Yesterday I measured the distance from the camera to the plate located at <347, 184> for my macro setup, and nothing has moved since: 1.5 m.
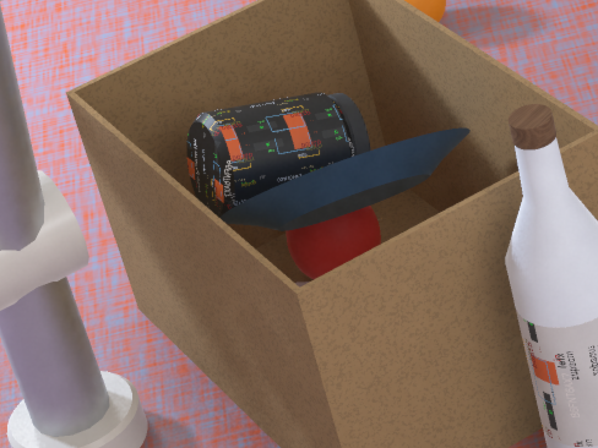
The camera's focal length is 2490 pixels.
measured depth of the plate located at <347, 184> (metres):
1.5
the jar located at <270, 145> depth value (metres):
1.6
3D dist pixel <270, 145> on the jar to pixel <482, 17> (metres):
0.4
